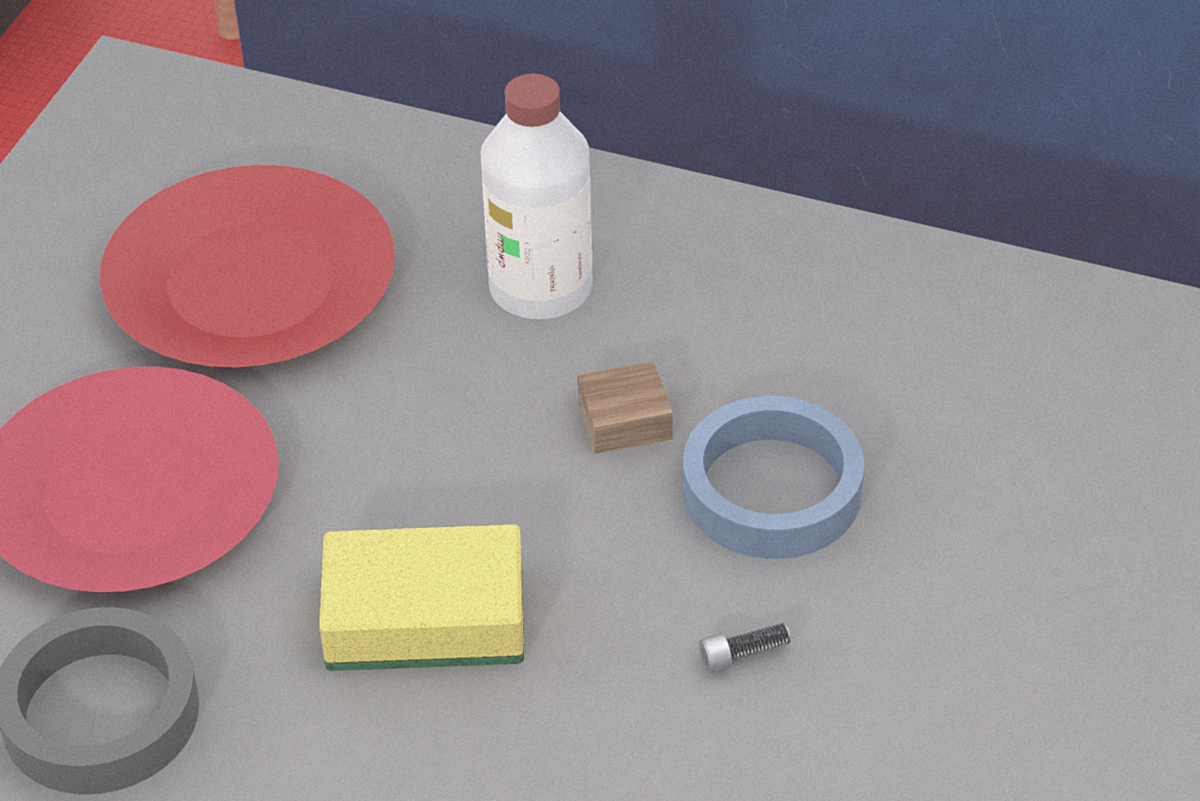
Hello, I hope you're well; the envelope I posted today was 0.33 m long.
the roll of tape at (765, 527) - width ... 0.1 m
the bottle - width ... 0.06 m
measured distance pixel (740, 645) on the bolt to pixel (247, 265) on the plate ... 0.41 m
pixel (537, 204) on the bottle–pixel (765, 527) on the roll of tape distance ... 0.23 m
